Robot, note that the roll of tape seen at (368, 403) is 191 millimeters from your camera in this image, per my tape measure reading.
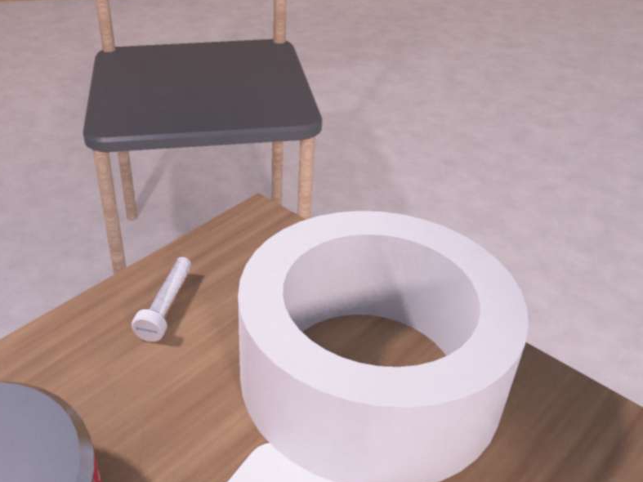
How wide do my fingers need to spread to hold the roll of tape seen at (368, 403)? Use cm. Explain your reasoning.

Distance = 19.1 cm (from the question)
Edges: (239, 304), (508, 393)
Size in pixels = sqrt((508 - 239)^2 + (393 - 304)^2) = 283 px
Focal length: about 700 px
Real size = distance * size in pixels / focal length = 19.1 * 283 / 700 = 7.7 cm
